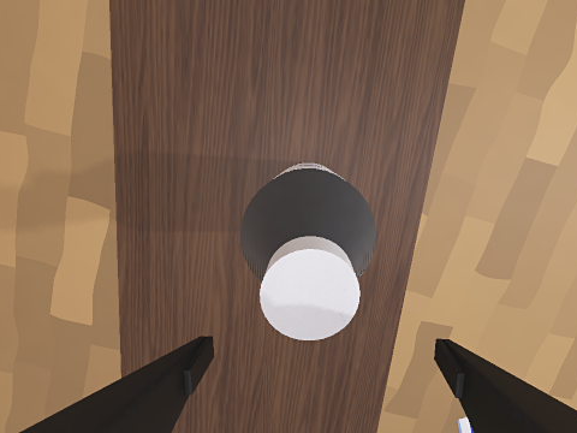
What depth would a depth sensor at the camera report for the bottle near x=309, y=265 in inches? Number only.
3.2

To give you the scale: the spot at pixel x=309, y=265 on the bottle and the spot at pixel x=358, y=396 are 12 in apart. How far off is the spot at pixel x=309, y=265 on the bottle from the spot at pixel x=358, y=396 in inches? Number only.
12

